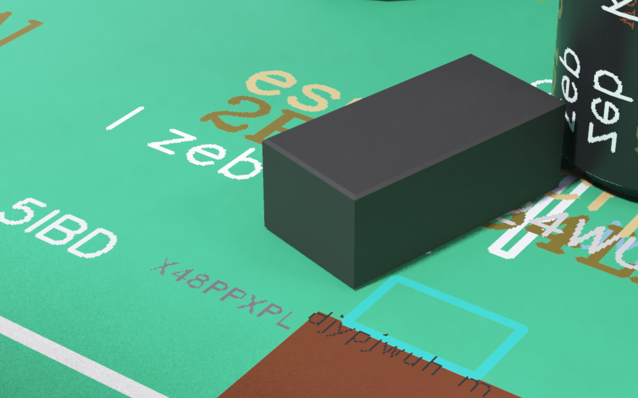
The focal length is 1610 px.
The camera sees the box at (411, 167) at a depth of 364 millimetres.
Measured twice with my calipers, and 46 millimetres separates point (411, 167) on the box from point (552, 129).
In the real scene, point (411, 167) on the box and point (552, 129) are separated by 46 millimetres, point to point.
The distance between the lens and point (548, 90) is 448 millimetres.
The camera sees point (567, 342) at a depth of 354 millimetres.
